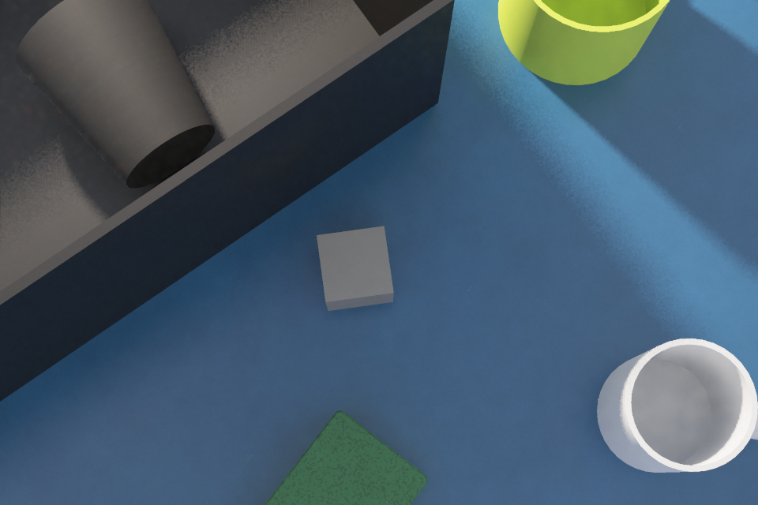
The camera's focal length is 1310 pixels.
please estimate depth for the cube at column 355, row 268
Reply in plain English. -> The distance from the camera to the cube at column 355, row 268 is 28.3 inches.
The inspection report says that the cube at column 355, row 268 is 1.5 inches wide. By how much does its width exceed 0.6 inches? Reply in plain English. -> That comes to 0.9 inches.
